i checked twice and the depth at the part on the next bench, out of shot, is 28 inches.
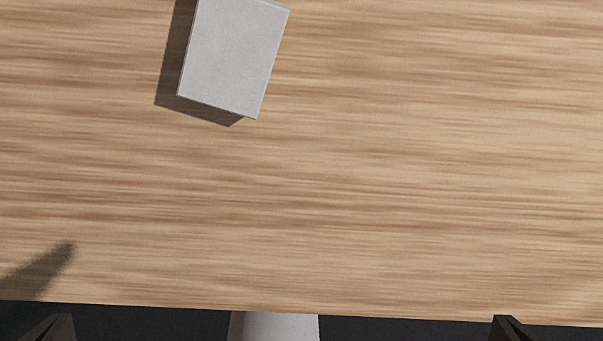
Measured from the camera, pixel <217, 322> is 59.4 inches away.
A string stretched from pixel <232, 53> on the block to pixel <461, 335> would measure 60.4 inches.
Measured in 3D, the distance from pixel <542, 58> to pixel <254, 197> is 8.3 inches.
